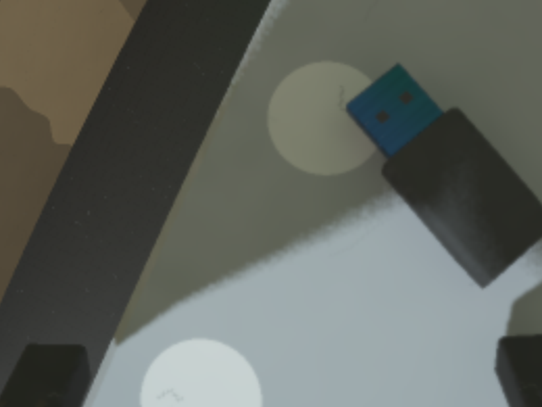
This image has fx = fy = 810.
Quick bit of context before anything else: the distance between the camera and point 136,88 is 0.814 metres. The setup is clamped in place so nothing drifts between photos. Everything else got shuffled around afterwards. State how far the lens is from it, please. The stated value is 0.814 metres.
